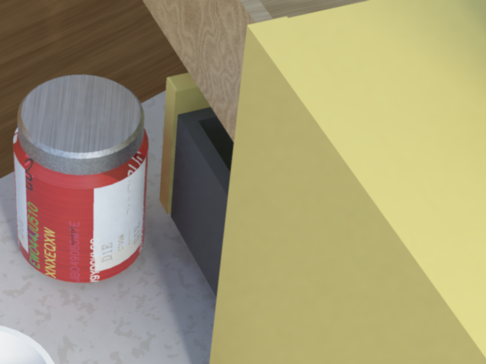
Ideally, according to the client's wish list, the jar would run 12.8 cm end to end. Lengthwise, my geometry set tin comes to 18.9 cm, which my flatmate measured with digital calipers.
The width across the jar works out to 6.8 cm.
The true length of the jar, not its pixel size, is 11 cm.
